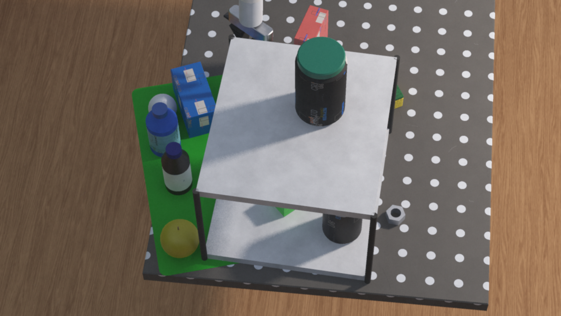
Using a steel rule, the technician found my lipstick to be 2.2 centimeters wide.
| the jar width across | 9 centimeters |
